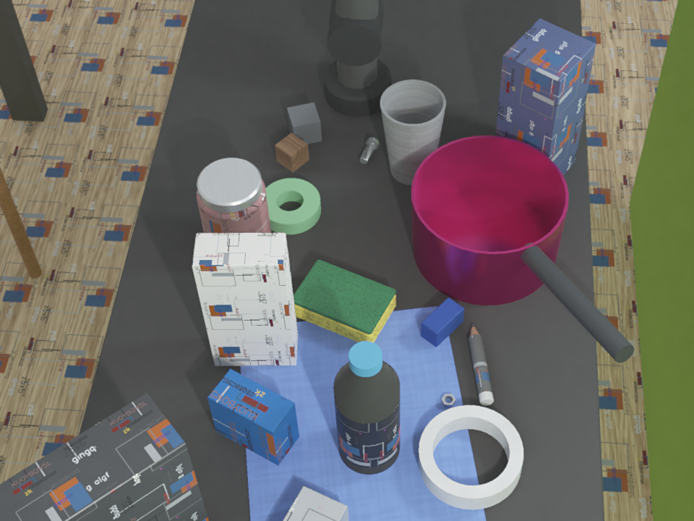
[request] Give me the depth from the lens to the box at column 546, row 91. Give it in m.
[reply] Approximately 1.24 m.
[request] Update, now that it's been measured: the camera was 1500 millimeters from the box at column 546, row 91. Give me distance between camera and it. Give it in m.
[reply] 1.5 m.
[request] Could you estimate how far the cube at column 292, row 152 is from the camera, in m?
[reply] Approximately 1.679 m.
